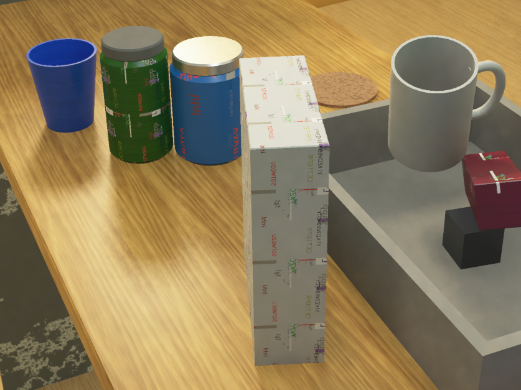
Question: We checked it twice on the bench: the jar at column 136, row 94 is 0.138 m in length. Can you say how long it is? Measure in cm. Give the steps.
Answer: True size = 13.8 cm (as stated)
No estimate is needed, so the answer is 13.8 cm.
